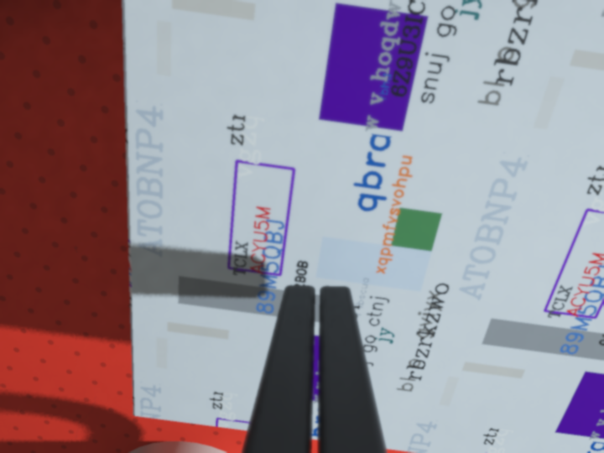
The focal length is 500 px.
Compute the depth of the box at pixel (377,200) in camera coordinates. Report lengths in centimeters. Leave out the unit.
10.9
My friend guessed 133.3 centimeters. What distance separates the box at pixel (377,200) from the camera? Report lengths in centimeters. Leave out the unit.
10.9
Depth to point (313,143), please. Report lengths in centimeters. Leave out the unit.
10.4
